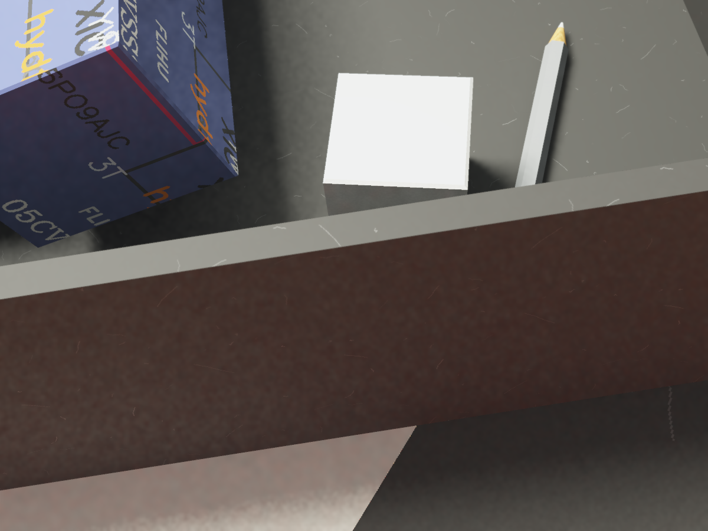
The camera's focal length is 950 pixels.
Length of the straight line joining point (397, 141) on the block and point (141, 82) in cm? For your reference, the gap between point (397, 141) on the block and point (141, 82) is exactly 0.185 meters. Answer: 18.5 cm, going by the figure you gave.
